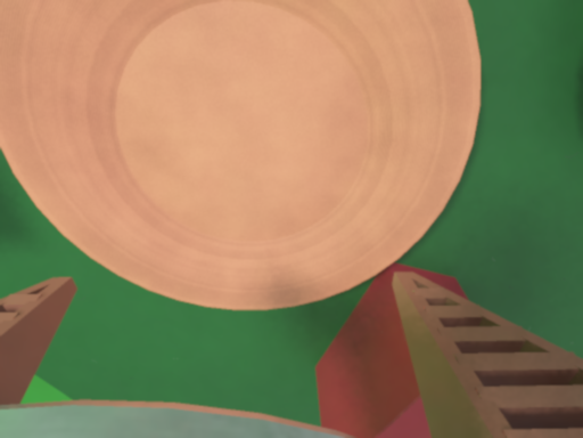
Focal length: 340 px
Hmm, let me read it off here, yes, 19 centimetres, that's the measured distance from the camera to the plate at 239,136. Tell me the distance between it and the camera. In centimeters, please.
19cm
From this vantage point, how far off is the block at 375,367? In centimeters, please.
23.4cm
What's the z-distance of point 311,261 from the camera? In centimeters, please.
23.7cm
